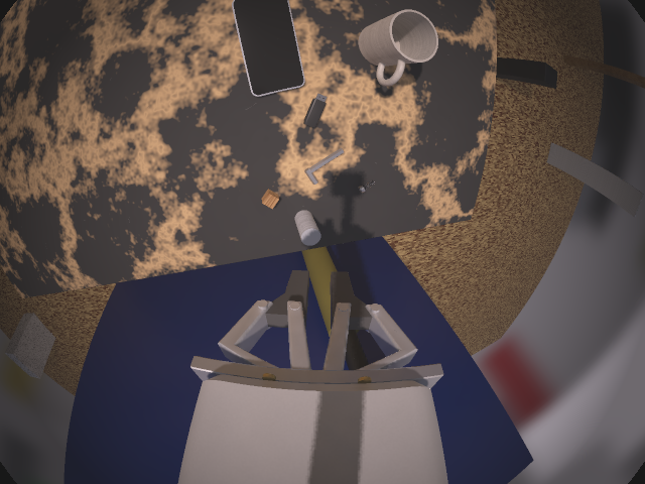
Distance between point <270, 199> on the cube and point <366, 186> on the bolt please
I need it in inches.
About 6.3 in.

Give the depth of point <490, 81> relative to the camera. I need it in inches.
Approximately 13 in.

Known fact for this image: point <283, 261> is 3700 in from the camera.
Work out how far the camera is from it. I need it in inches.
It looks closer to 38.6 in, so I'd double-check that 3700 in.

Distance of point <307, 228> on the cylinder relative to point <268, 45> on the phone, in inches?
They're about 10.6 in apart.

